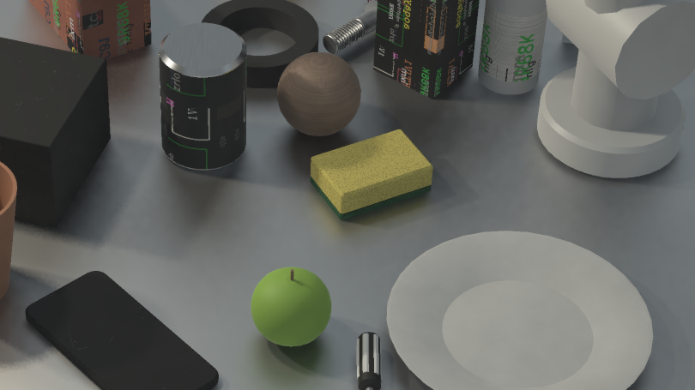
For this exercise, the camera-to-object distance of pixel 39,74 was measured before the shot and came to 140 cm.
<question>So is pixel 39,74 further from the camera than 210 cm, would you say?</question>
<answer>no</answer>
